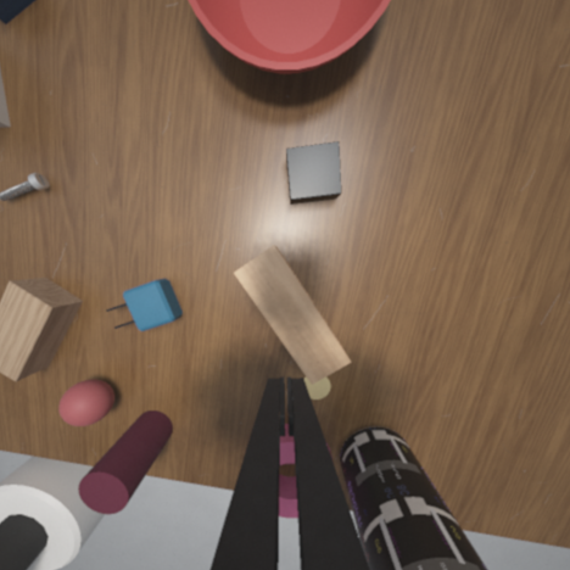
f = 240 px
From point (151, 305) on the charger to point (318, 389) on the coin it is 130 mm.
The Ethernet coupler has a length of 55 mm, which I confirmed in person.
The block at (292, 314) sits 129 mm from the camera.
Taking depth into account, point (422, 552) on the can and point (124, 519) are 1733 mm apart.
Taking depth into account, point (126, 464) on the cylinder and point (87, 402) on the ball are 51 mm apart.
